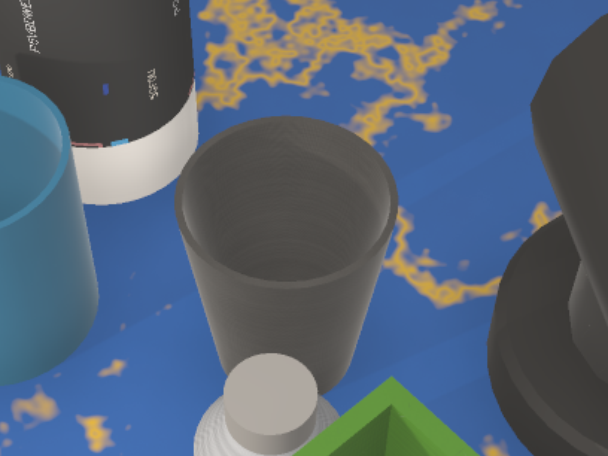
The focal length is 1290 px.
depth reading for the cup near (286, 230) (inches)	21.4
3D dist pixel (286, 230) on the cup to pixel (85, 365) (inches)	4.1
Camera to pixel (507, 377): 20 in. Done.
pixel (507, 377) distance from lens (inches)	20
